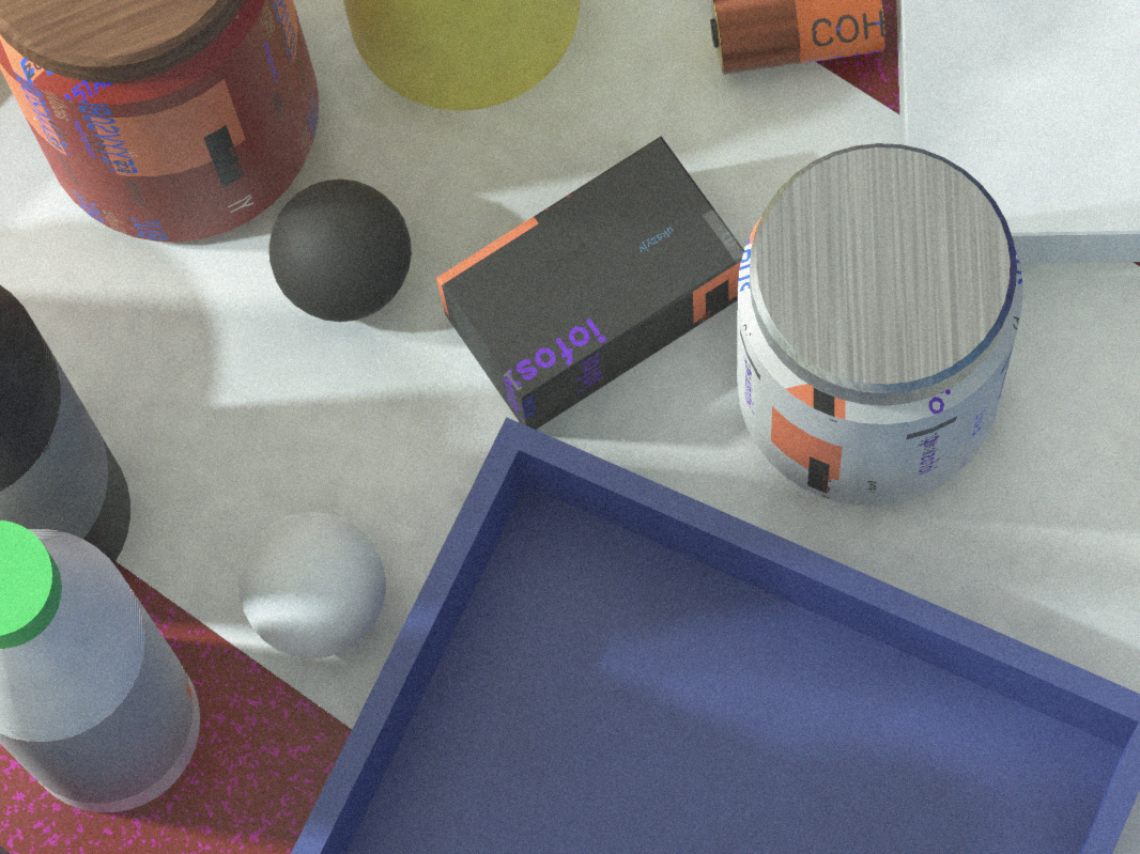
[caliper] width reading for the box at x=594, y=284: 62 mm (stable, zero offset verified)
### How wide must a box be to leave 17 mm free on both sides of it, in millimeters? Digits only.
96

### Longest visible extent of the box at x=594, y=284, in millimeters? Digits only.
95

